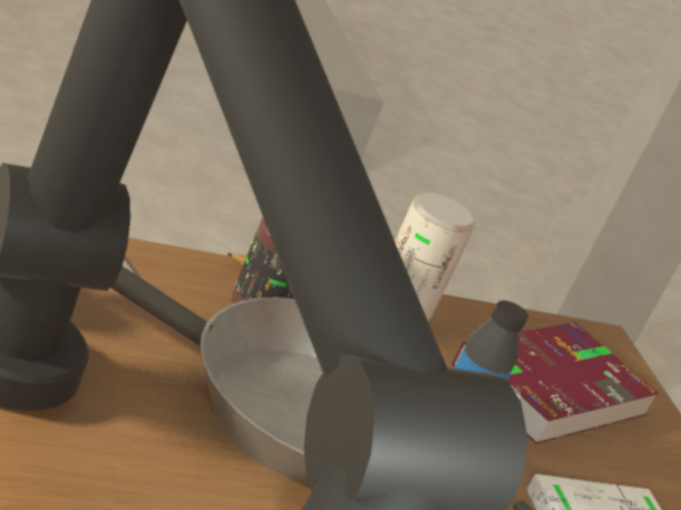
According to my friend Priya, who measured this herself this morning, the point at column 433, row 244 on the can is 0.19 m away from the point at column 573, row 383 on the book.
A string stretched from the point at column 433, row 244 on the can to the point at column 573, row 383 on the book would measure 0.19 m.
